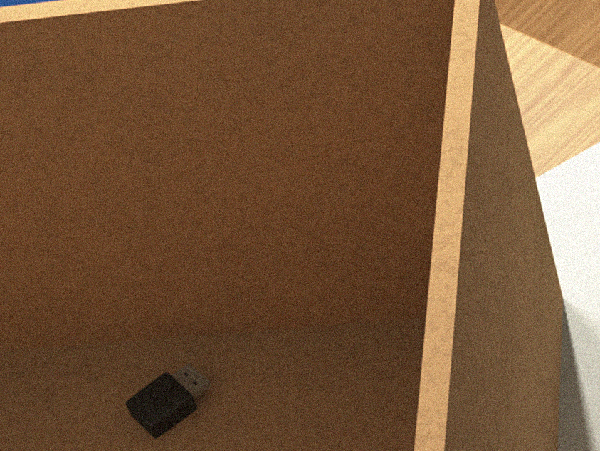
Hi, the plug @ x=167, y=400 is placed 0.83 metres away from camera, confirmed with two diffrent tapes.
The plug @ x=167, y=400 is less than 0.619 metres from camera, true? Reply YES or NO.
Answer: NO.
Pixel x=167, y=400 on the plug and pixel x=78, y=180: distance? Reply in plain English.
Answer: The straight-line distance between pixel x=167, y=400 on the plug and pixel x=78, y=180 is 0.091 metres.
